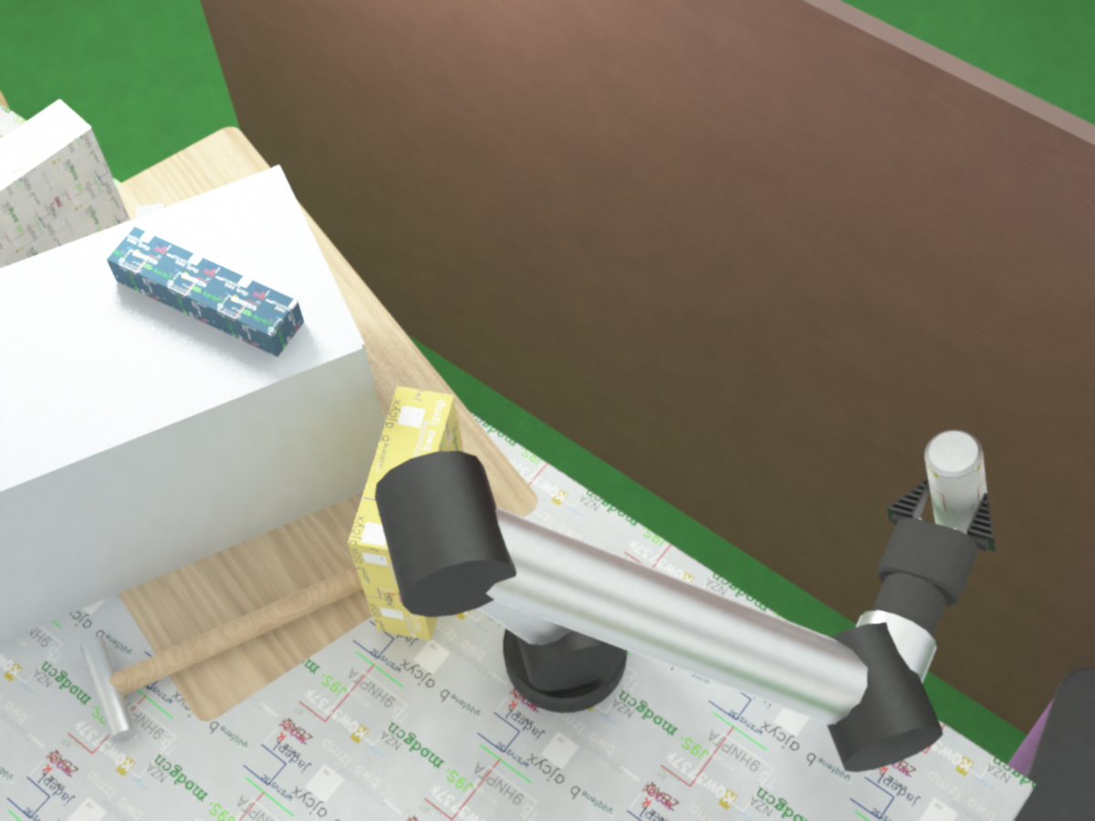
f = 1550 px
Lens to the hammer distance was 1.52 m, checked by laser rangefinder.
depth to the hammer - 1.52 m
